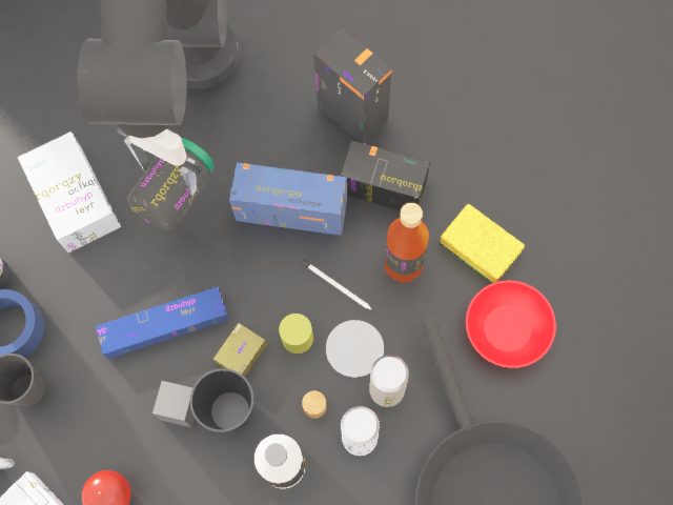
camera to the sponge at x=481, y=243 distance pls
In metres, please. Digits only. 1.546
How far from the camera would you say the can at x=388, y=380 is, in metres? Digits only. 1.381
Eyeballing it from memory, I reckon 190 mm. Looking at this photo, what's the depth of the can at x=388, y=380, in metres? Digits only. 1.381
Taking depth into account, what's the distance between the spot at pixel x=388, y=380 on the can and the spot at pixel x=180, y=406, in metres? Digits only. 0.307
